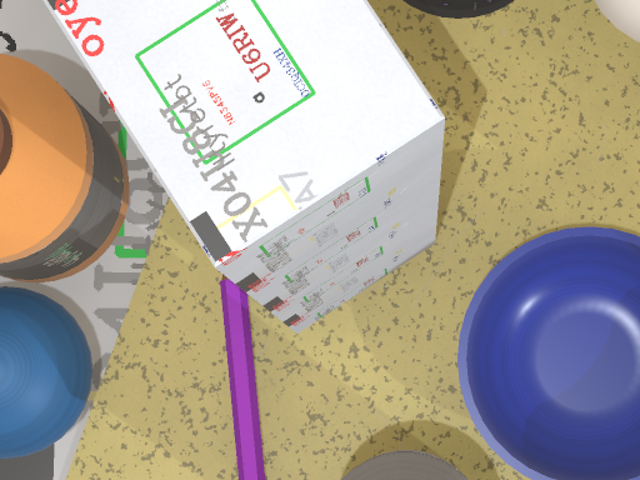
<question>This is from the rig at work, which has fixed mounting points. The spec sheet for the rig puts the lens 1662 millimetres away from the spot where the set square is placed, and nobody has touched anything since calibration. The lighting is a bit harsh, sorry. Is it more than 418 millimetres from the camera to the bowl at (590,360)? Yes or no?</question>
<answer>Yes.</answer>
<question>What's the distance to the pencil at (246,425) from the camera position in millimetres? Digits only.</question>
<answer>706</answer>
